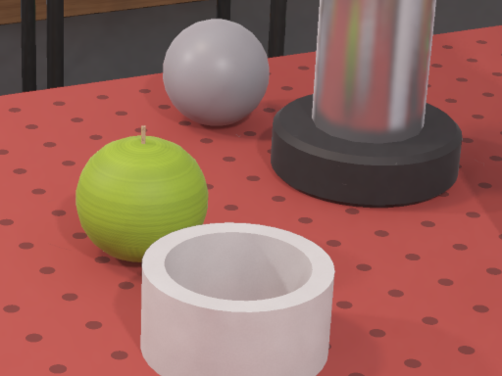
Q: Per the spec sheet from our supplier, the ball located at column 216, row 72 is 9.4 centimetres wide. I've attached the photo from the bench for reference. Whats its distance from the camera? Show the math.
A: Physical size: about 9.4 cm, as given
Opposite edges: (178, 35), (253, 109)
Size in pixels = sqrt((253 - 178)^2 + (109 - 35)^2) = 105 px
Focal length: about 1540 px
Depth = focal length * physical size / size in pixels = 1540 * 9.4 / 105 = 137.9 cm
